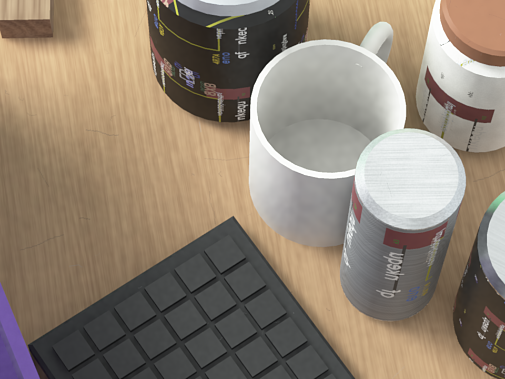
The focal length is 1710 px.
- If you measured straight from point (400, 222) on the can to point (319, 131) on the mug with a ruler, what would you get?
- Close to 17.2 cm.
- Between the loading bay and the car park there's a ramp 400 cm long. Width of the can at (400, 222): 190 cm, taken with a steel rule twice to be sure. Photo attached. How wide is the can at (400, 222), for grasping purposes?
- About 5.1 cm, going by the photo. Is 190 cm a typo?
